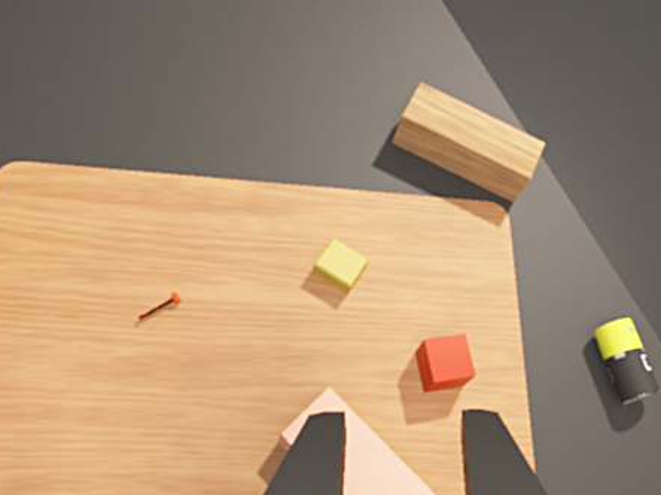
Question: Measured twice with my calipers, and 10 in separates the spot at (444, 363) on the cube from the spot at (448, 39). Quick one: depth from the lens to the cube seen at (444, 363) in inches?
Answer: It's 15 in away.

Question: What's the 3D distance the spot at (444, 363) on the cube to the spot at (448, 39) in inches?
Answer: According to the information above, 10 in.

